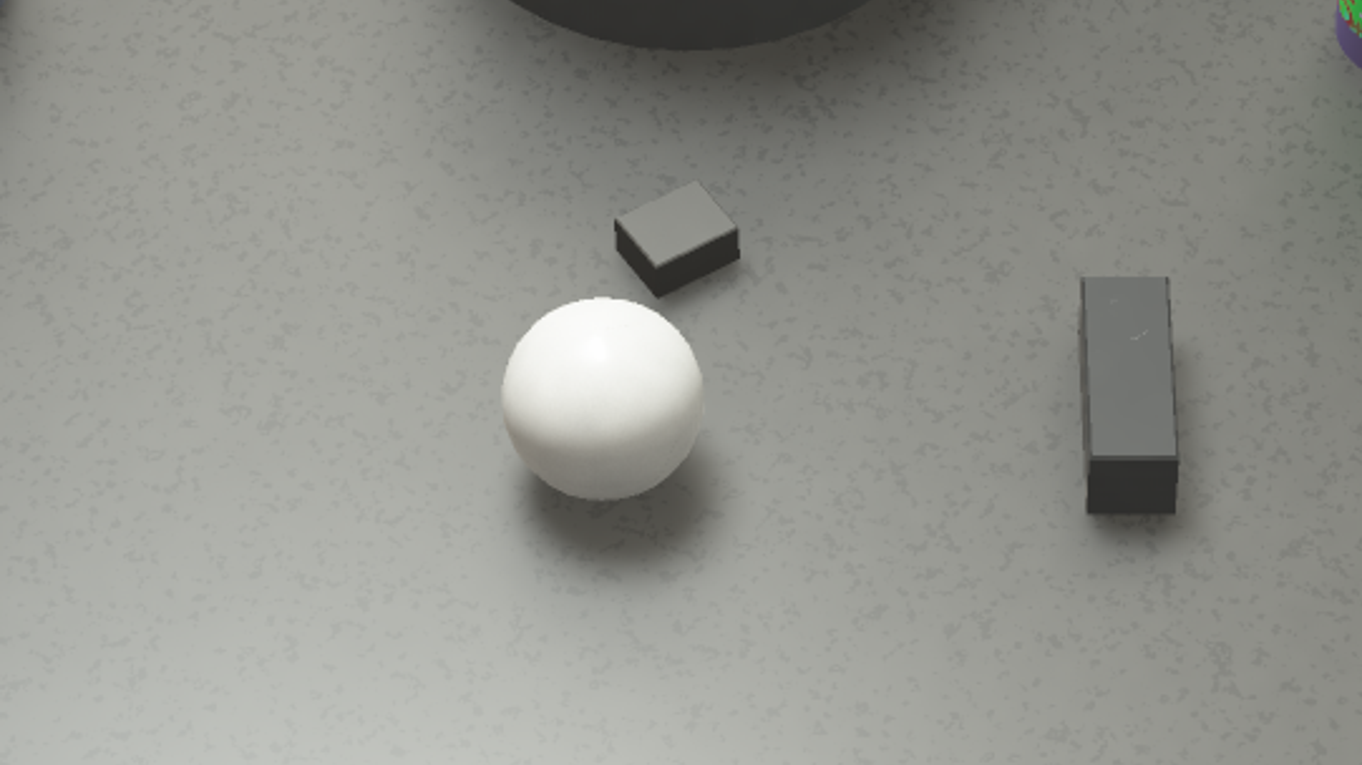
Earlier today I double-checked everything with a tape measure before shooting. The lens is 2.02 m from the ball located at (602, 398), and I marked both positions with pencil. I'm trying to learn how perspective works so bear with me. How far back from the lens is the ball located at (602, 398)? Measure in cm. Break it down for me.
Depth = 202.0 cm (as stated)
So the depth is 202.0 cm.
